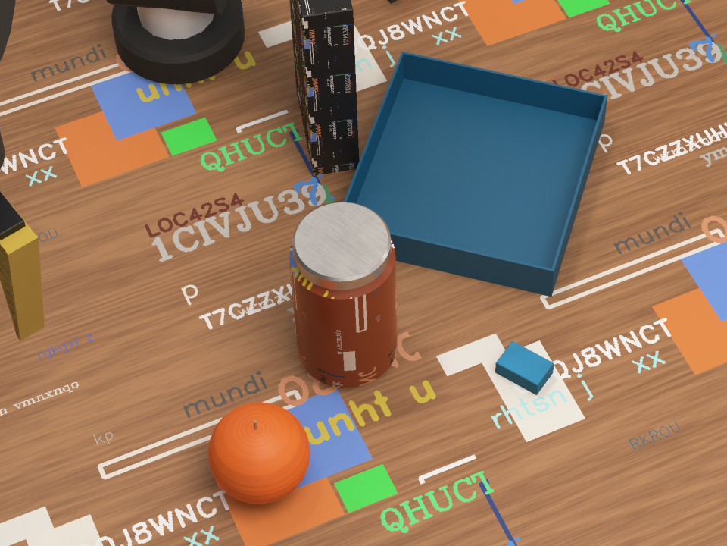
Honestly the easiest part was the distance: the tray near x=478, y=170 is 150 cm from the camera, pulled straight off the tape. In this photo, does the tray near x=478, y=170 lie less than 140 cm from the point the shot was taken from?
No

